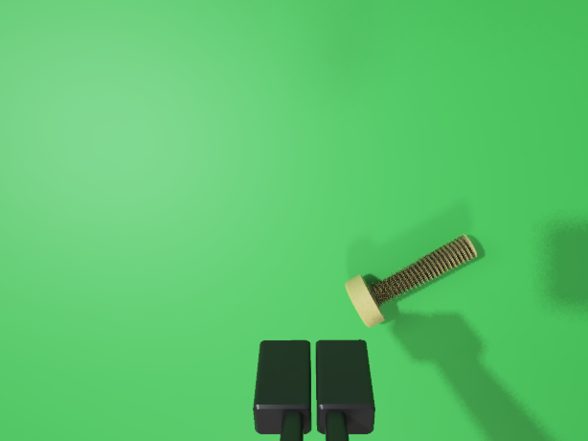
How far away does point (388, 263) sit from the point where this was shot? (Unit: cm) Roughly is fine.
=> About 16 centimetres
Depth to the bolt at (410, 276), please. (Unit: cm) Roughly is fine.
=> About 15 centimetres
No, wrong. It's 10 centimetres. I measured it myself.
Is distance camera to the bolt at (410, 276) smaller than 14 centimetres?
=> Yes
